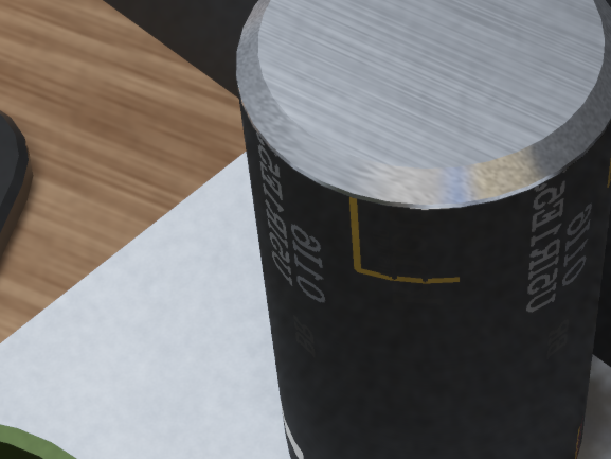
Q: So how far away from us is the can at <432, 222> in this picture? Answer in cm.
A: 26.7
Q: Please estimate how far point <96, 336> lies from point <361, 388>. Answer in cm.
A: 10.6
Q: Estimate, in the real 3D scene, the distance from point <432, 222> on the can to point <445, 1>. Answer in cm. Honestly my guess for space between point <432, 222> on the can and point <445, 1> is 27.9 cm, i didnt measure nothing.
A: 4.2
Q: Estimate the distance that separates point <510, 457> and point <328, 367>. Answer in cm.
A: 4.4
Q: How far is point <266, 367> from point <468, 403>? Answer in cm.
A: 9
